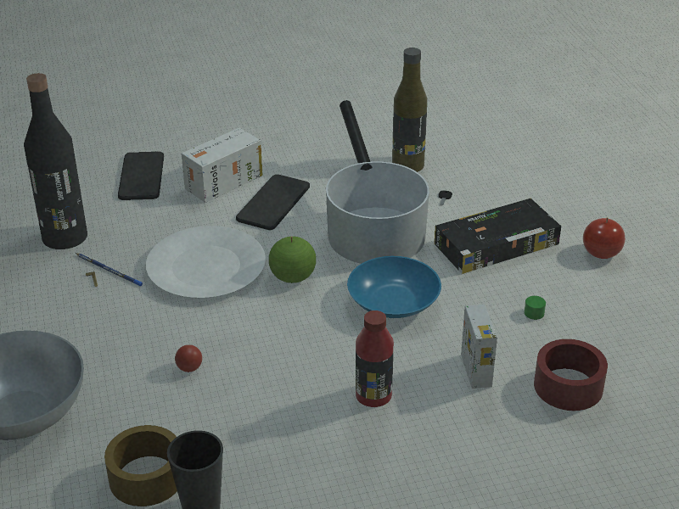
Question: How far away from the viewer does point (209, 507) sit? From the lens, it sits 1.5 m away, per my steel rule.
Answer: 1.5 m.

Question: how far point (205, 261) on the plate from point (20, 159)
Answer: ~0.51 m.

